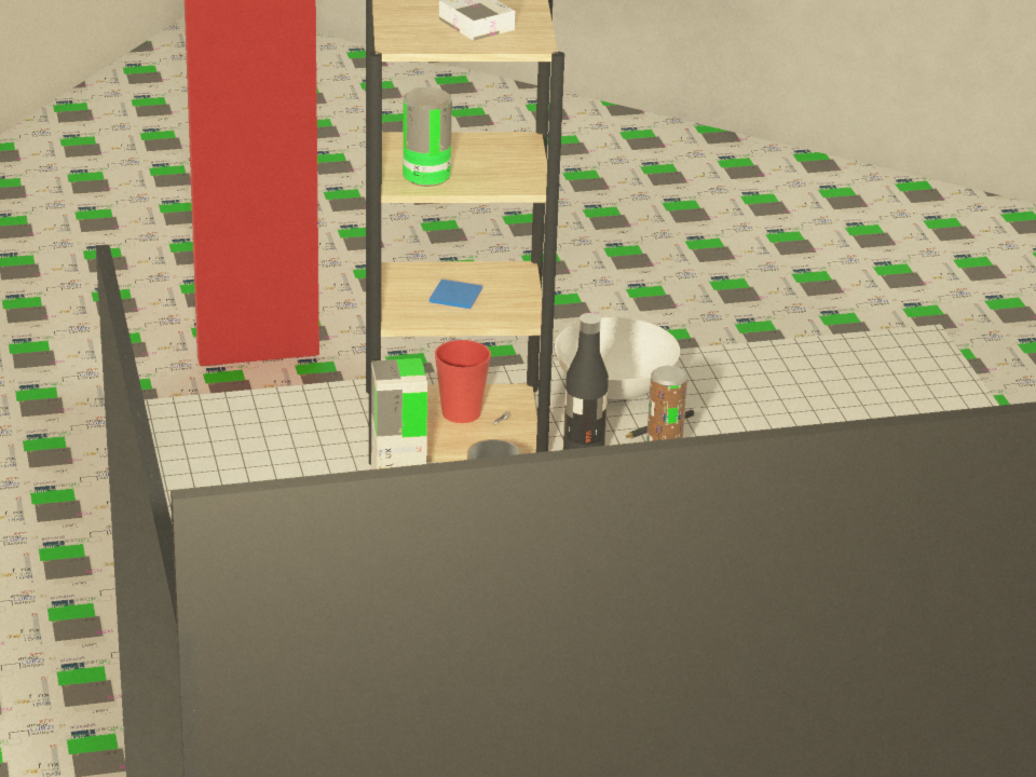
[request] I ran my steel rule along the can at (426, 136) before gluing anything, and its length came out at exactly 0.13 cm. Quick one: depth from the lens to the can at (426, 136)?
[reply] It's about 3.67 m away.
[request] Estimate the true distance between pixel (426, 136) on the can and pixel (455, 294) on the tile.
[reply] 0.29 m or so.
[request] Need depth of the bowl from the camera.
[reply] It's about 4.16 m away.
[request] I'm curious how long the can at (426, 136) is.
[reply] Roughly 0.13 m. The 0.13 cm figure must have the wrong number or unit.
